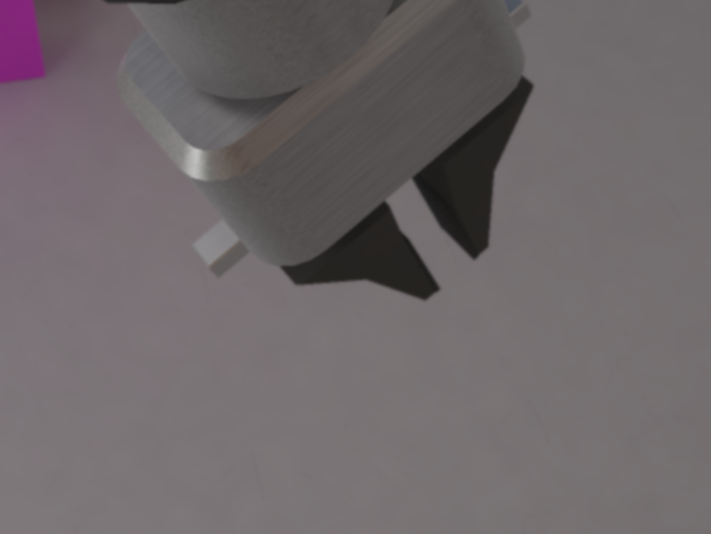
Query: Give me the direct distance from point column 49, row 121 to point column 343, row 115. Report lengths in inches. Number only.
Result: 74.2
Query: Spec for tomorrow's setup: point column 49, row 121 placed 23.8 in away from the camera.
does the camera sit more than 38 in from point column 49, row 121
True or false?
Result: True
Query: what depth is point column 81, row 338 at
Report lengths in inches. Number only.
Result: 67.5
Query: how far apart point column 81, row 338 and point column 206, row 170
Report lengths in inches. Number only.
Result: 58
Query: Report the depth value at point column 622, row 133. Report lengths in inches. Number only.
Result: 82.1
